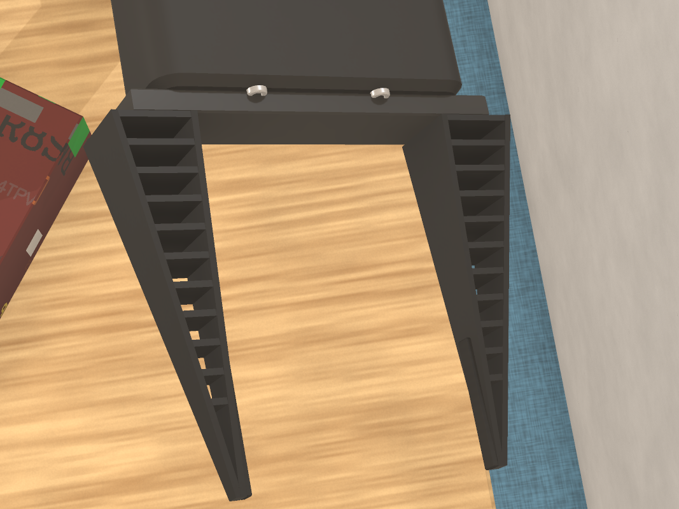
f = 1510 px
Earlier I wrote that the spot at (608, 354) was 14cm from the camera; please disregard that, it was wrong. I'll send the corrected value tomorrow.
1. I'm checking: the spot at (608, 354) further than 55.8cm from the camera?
yep
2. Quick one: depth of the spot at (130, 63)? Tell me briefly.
Around 36.3cm.
